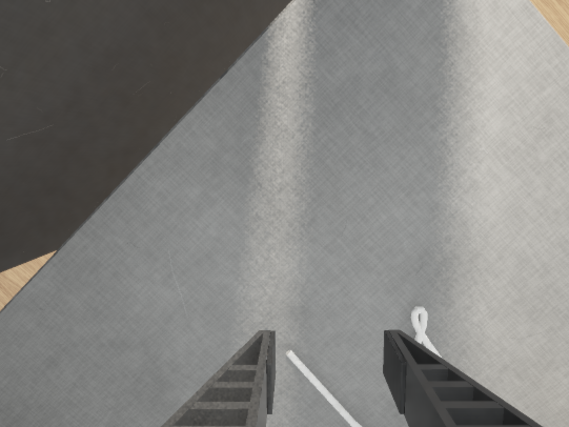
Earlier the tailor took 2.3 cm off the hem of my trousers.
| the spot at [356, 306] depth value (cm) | 24.4 |
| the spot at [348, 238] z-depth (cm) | 23.5 |
